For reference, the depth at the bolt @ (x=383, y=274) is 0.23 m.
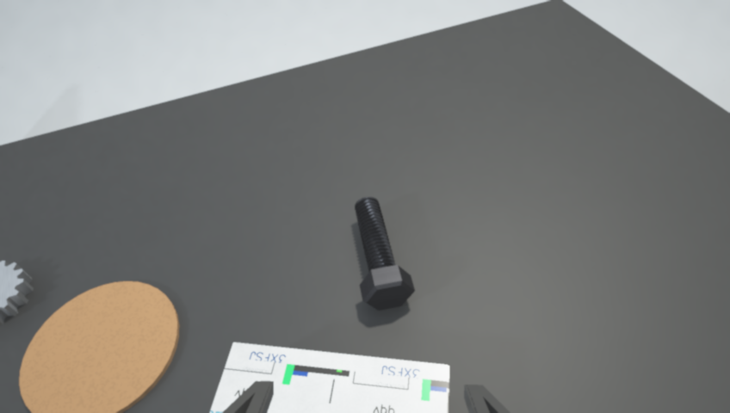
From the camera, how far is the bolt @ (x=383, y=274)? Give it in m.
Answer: 0.23 m
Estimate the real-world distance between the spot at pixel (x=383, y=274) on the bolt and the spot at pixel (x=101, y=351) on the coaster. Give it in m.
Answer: 0.142 m
